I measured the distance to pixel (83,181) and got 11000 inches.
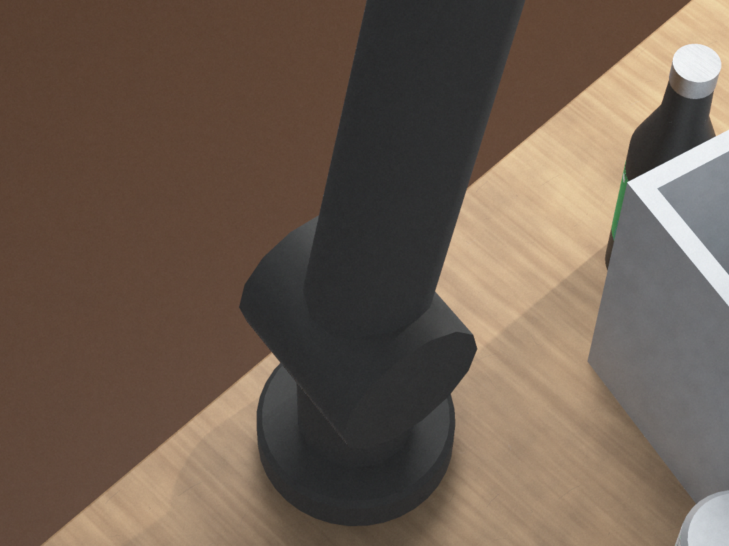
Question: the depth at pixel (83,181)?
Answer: I think there's been a mix-up: it looks like 96.7 inches, not 11000 inches.

